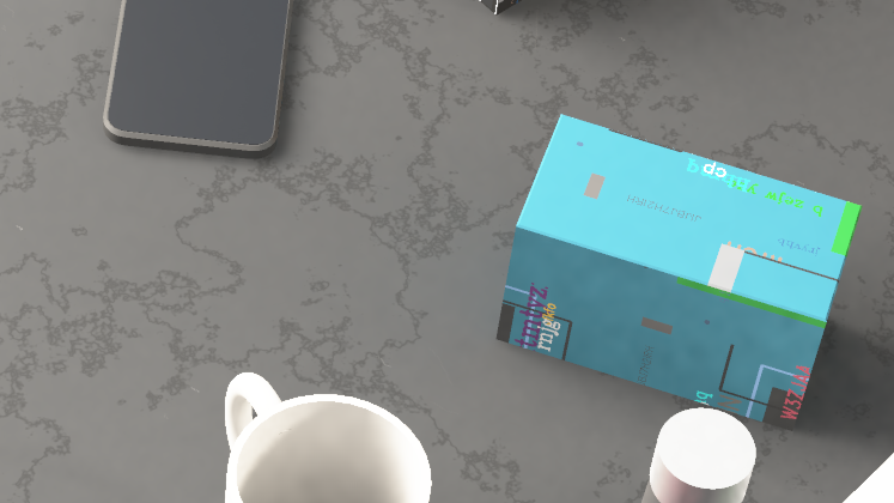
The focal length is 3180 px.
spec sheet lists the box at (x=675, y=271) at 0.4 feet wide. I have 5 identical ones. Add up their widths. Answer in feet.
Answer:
2 feet.
